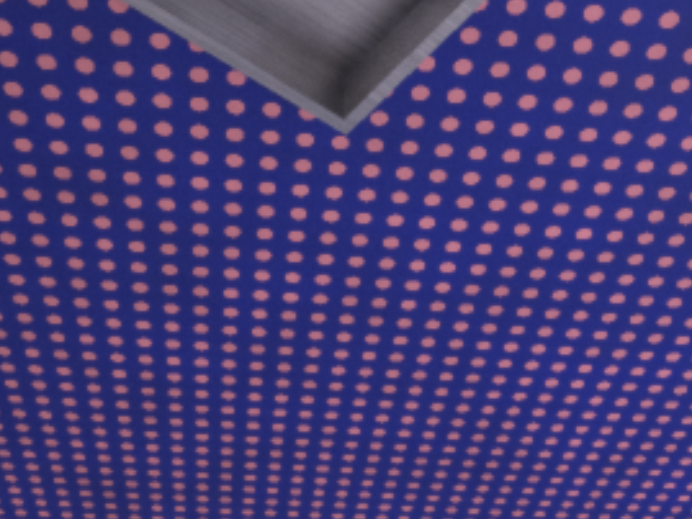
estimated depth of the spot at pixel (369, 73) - 32.5 centimetres
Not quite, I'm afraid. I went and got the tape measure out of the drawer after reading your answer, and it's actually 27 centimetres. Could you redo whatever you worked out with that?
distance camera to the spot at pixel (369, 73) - 27 centimetres
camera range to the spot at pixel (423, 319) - 36.9 centimetres
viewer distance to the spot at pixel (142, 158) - 30.9 centimetres
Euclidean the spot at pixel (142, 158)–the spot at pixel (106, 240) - 4.2 centimetres
